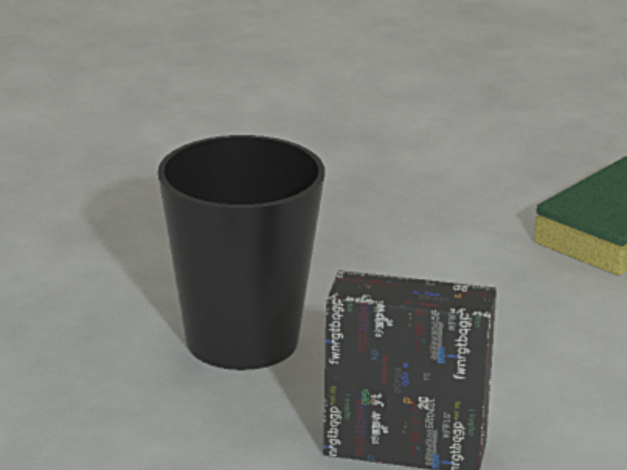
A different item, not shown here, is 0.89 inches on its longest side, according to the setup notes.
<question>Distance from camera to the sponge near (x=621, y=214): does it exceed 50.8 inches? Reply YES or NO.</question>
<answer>NO</answer>
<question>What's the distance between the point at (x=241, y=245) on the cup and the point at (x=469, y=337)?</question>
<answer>5 inches</answer>
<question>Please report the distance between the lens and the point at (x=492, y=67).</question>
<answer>50.6 inches</answer>
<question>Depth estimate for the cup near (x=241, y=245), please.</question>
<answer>35.4 inches</answer>
